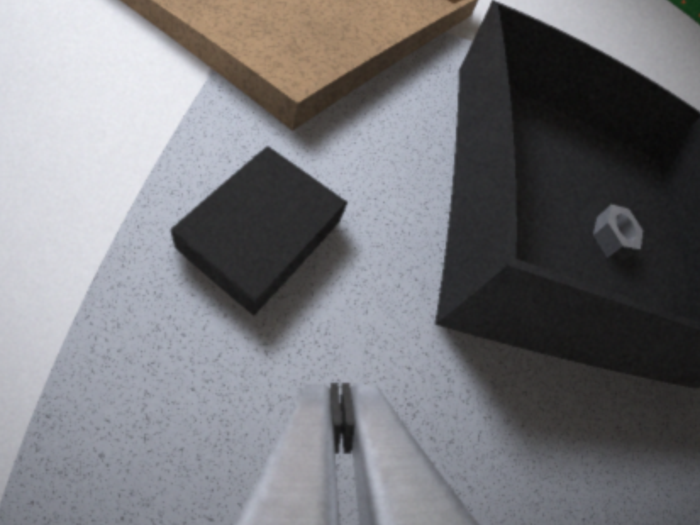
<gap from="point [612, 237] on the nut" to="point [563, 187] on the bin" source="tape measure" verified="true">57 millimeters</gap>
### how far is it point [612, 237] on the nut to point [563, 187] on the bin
57 millimeters

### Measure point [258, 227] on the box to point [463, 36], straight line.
310 millimeters

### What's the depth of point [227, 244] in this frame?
207 millimeters

